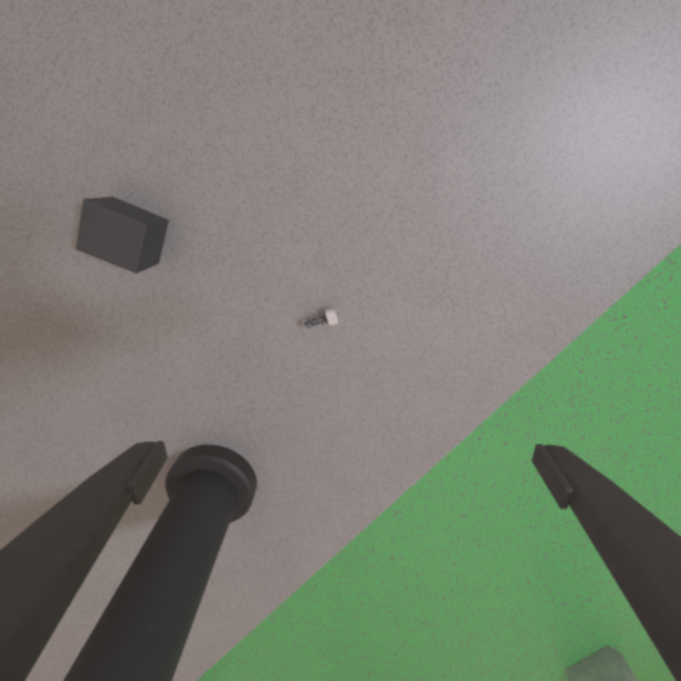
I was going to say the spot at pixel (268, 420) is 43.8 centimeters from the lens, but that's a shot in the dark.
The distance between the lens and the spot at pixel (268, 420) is 38.9 centimeters.
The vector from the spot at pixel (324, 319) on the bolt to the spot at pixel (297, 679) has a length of 227 centimeters.
